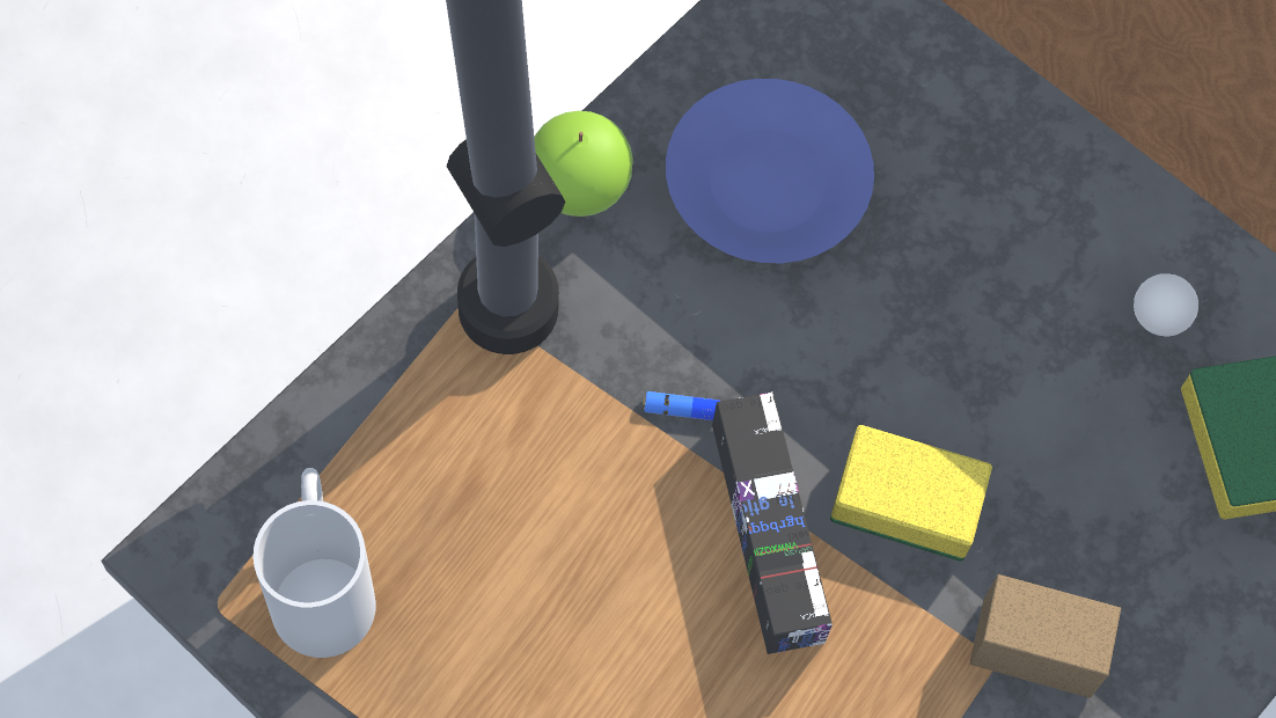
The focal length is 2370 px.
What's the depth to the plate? It's roughly 1.68 meters from the lens.
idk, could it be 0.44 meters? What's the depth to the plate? I'd estimate 1.68 meters.
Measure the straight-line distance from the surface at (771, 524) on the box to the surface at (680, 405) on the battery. I get 0.11 meters.
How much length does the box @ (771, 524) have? My estimate is 0.17 meters.
